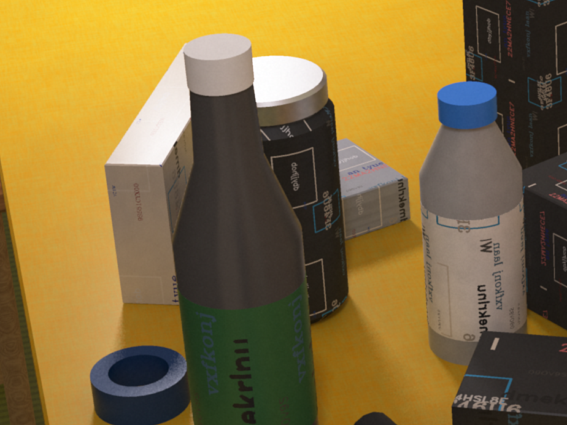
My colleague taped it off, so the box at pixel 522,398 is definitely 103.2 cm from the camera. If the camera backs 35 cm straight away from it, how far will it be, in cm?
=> 138.2 cm.
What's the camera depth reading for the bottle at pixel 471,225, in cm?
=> 107.7 cm.
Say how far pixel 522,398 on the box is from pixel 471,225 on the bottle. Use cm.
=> 9.8 cm.
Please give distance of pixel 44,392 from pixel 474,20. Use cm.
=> 34.7 cm.
